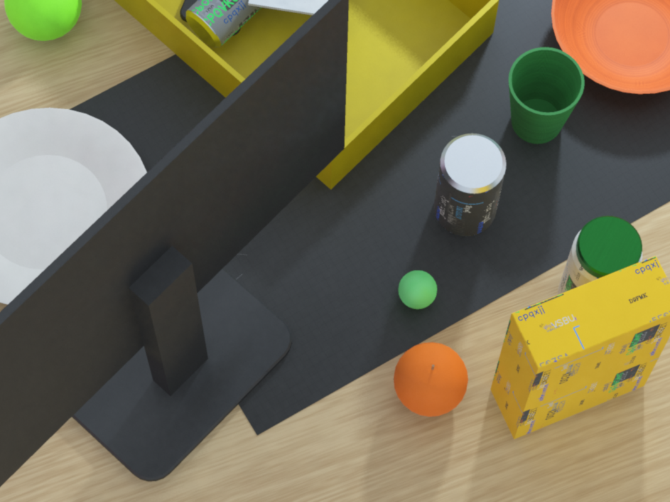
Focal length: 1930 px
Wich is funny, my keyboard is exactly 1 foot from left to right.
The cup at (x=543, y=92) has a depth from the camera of 6.8 feet.
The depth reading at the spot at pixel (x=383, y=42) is 6.9 feet.
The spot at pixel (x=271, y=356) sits 6.5 feet from the camera.
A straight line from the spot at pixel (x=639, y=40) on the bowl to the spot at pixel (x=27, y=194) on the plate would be 2.2 feet long.
